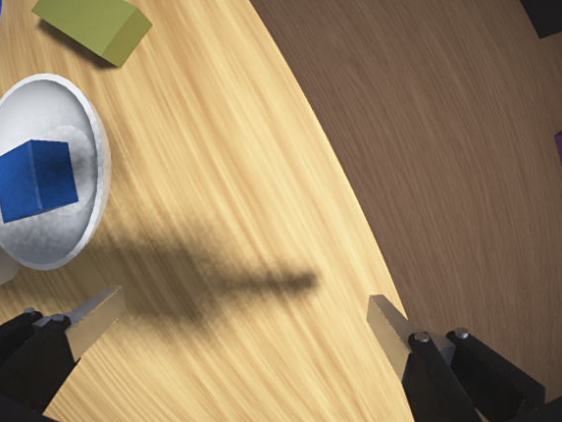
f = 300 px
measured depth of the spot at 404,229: 105 centimeters
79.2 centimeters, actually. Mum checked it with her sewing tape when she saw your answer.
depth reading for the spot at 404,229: 79.2 centimeters
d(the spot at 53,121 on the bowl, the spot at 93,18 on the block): 4.6 centimeters
